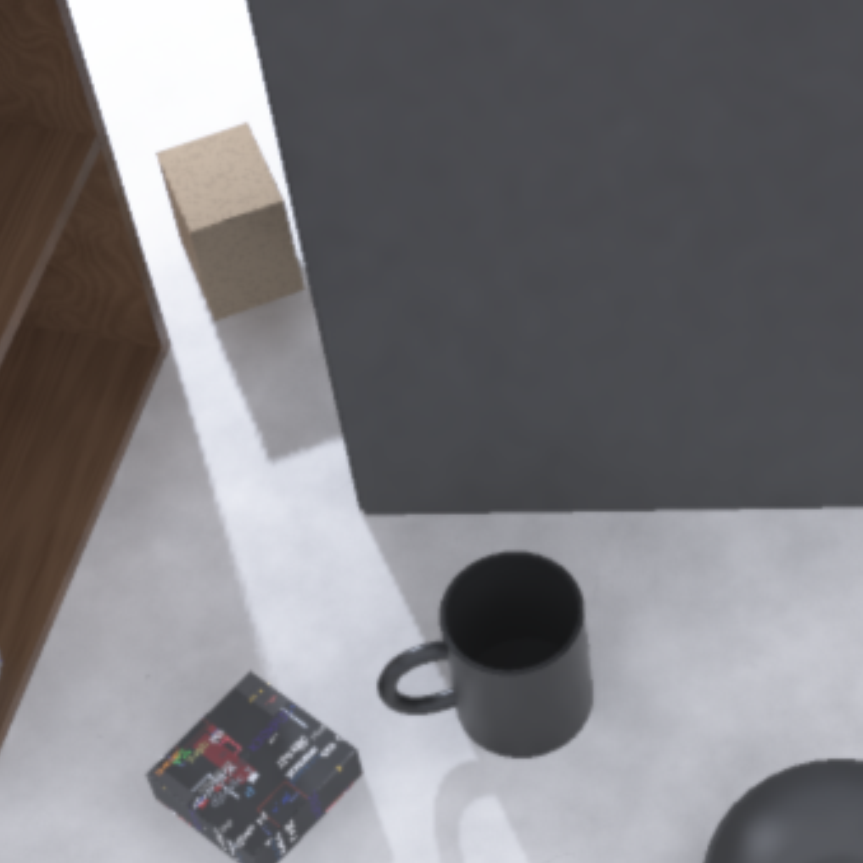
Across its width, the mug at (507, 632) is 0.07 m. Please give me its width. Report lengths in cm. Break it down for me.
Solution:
Real size = 7.0 cm (given)
There's nothing to calculate: the width is 7.0 cm.
